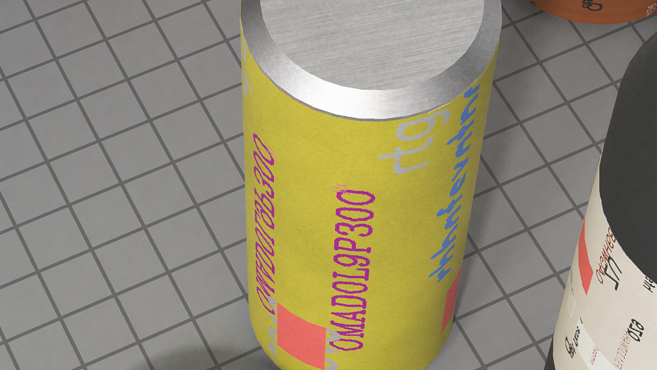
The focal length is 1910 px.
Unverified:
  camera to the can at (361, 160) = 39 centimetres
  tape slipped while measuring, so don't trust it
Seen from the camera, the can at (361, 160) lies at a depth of 38.5 centimetres.
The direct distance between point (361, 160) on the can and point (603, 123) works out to 16 centimetres.
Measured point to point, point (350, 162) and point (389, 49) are 2.5 centimetres apart.
